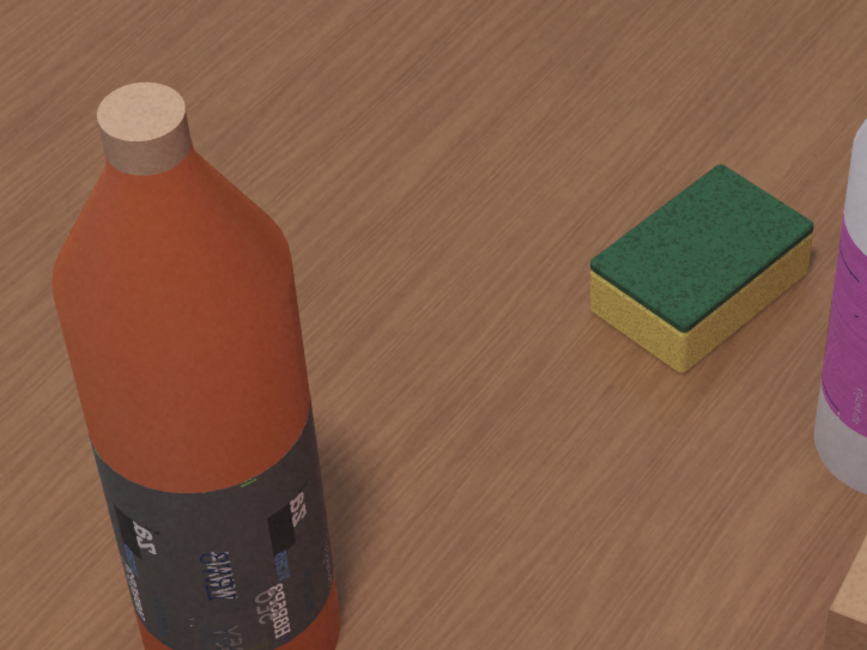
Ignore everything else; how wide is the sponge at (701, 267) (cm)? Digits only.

7.2

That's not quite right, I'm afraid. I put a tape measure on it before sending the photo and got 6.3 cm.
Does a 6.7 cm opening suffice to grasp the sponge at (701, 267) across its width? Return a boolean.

True

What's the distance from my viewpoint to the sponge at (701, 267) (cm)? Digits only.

95.4

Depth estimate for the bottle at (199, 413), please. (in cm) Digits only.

71.1

